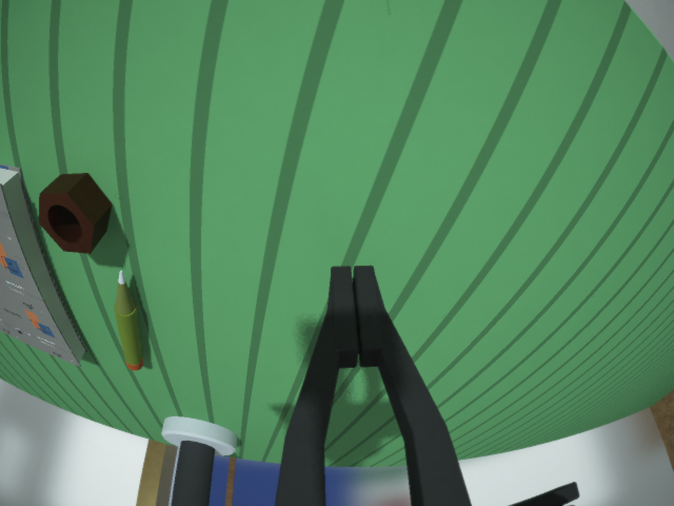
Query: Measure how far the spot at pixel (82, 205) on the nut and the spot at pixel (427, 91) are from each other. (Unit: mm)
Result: 139 mm
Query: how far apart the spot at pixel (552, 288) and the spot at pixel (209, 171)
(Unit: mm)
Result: 195 mm
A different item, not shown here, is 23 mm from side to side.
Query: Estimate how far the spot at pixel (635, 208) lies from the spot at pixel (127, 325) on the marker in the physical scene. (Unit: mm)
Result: 302 mm
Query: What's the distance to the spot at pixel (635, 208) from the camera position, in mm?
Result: 126 mm
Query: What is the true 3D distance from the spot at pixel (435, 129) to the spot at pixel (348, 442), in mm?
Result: 353 mm
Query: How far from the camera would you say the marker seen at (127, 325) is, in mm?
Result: 155 mm
